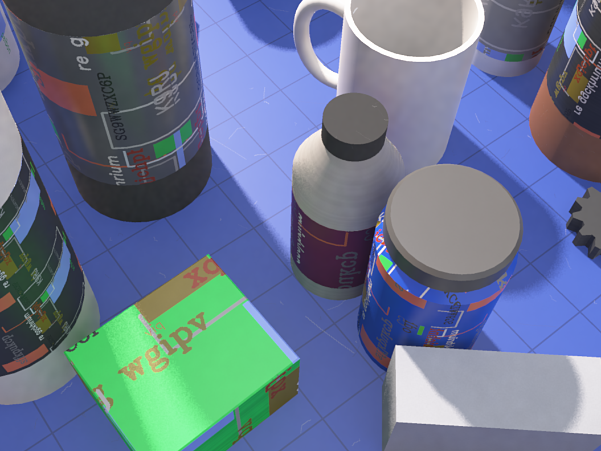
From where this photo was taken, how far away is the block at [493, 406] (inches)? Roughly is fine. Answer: 14 in.
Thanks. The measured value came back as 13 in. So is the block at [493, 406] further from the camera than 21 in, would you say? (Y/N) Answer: N.
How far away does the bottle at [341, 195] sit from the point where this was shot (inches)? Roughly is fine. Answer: 13 in.
